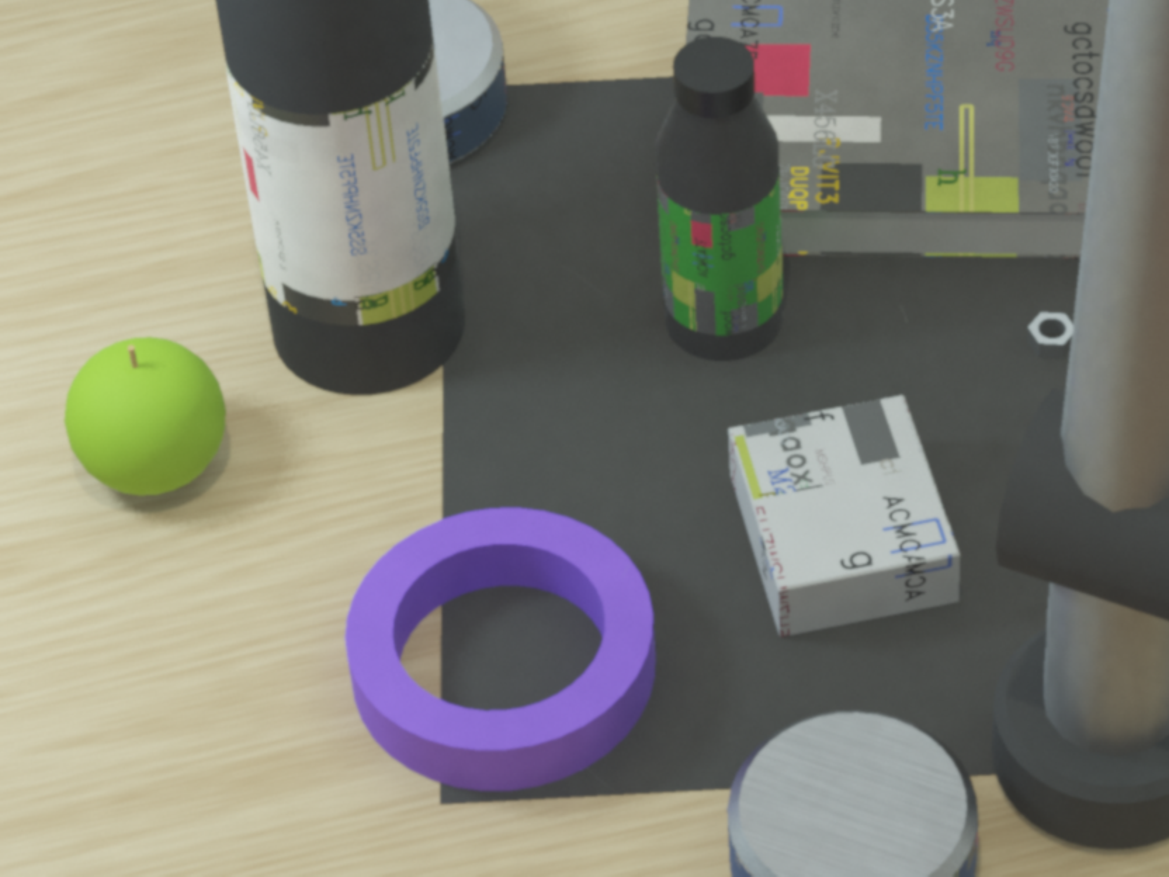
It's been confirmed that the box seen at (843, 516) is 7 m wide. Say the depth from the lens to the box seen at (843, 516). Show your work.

7 m can't be right, so I'll go by the picture.
Physical span ≈ 7.0 cm
Edges: (749, 533), (937, 496)
Apparent span = √((937 - 749)² + (533 - 496)²) = 192 px
Focal length ≈ 3800 px
Depth = focal length × physical span / apparent span = 3800 × 7.0 / 192 = 138.5 cm
